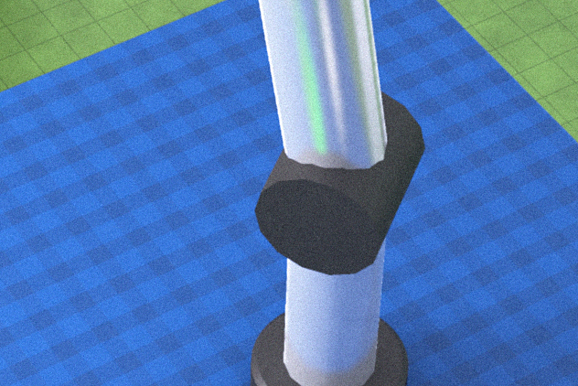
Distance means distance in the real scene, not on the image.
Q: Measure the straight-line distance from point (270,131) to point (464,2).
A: About 151 centimeters.
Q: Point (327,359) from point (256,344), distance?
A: About 7 centimeters.
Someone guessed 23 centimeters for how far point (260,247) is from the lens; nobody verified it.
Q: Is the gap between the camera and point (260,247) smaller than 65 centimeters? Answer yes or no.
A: No.
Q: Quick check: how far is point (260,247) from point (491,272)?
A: About 16 centimeters.
